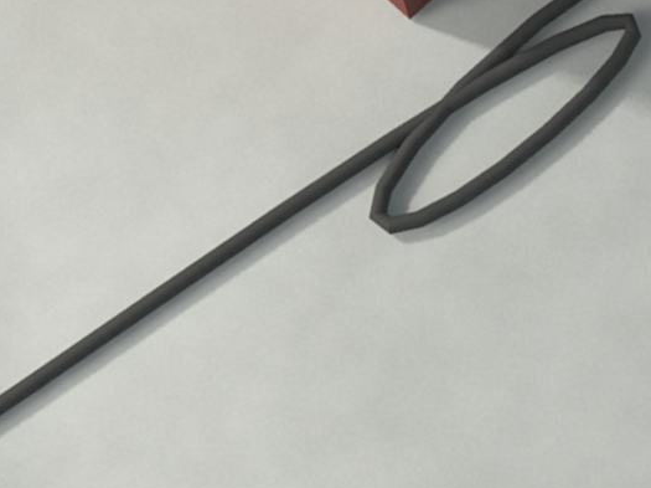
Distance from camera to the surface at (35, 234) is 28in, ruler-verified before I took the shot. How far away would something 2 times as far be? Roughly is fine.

56in.

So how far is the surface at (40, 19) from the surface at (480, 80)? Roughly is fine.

~4in.

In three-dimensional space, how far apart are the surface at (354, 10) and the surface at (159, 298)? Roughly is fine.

~3in.

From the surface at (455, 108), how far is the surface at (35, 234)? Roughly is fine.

~4in.

